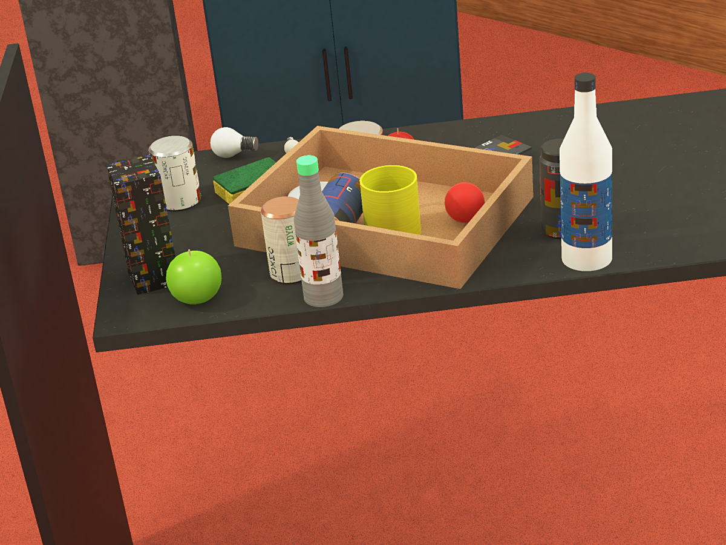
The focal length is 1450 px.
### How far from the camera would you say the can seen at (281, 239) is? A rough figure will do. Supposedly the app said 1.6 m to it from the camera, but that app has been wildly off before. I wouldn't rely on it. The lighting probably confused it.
2.2 m

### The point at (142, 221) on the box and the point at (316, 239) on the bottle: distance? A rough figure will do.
0.3 m

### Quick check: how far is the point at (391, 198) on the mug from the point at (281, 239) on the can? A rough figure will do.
0.2 m

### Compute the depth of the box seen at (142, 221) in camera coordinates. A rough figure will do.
2.2 m

